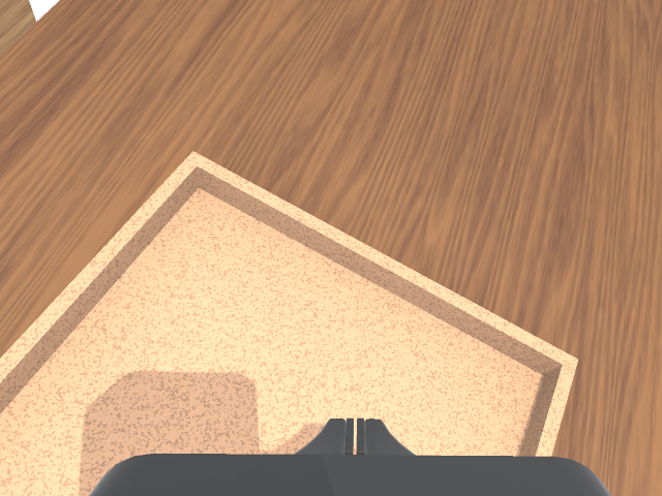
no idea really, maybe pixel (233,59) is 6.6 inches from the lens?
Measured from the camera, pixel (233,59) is 10 inches away.
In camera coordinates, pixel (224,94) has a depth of 9.6 inches.
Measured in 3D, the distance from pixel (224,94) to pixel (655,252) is 7.8 inches.
